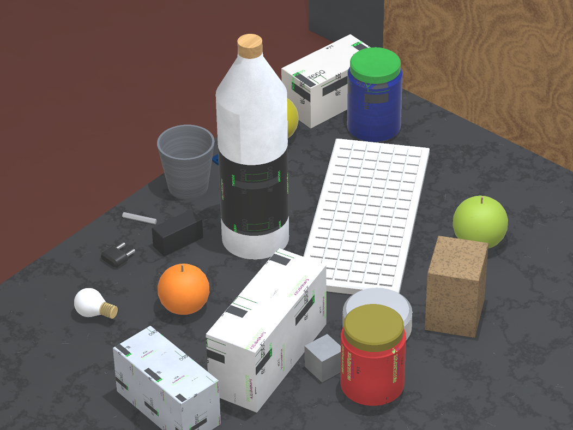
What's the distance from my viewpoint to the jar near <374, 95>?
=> 8.7 feet.
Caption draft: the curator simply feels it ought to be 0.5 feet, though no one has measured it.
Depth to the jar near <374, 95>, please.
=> 8.7 feet.
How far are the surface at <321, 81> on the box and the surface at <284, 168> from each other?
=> 0.9 feet.
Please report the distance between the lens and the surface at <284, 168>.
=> 8.1 feet.
